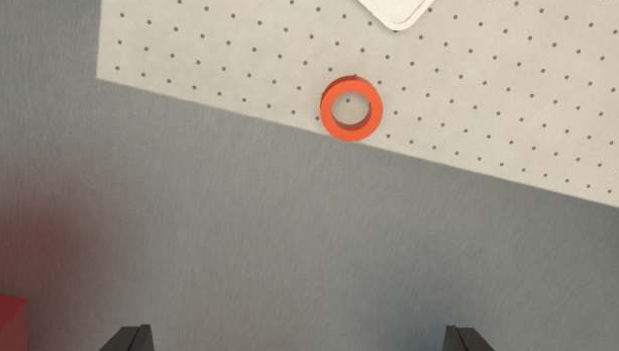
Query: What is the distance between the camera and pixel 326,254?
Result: 1.366 m
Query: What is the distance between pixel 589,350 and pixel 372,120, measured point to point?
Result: 1.488 m
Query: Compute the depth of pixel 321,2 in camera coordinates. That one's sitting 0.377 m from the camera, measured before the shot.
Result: 0.377 m
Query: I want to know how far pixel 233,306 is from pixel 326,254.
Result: 0.328 m
